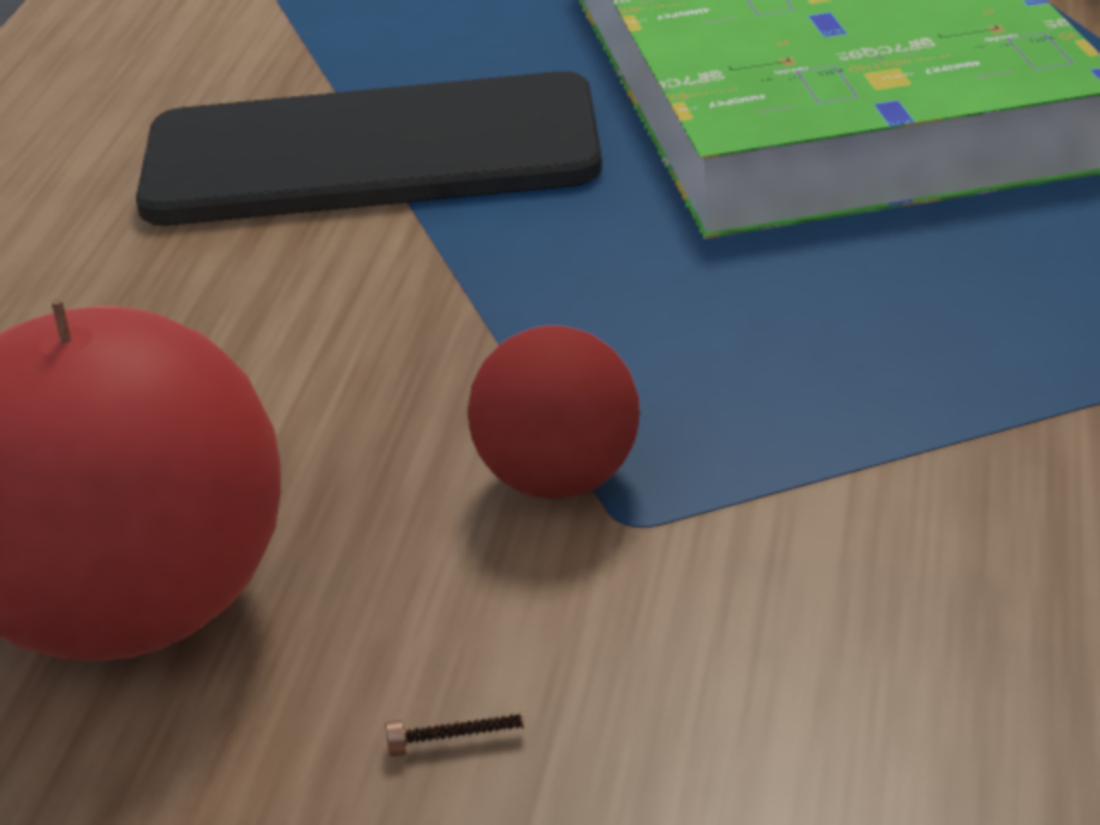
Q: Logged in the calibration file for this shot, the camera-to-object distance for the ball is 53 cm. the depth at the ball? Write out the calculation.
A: Depth = 53.0 cm (as stated)
There's nothing to calculate: the depth is 53.0 cm.
